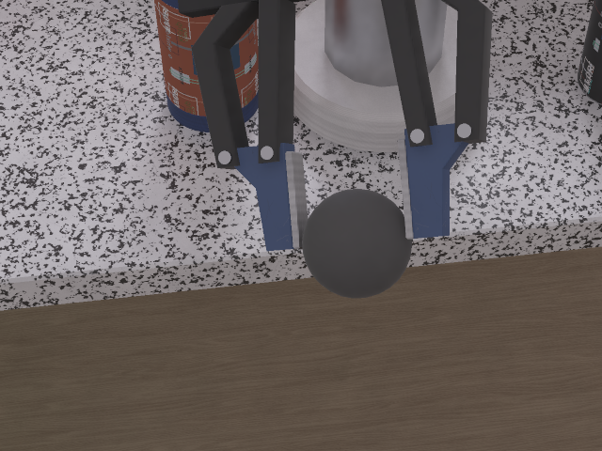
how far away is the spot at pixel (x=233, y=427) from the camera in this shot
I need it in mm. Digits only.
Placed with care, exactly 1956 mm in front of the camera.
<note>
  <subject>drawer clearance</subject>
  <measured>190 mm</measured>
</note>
1956
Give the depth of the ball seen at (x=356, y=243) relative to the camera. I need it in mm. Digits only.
452
